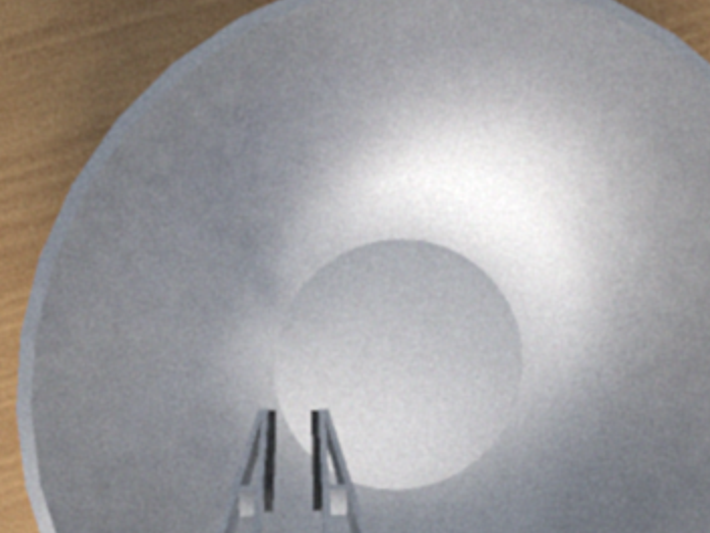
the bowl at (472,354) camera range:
20 centimeters.
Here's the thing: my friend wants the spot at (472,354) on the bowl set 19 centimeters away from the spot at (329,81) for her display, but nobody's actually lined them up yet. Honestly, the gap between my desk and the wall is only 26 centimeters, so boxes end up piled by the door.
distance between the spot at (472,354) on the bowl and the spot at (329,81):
9 centimeters.
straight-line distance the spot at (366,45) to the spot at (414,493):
13 centimeters.
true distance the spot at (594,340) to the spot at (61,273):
15 centimeters.
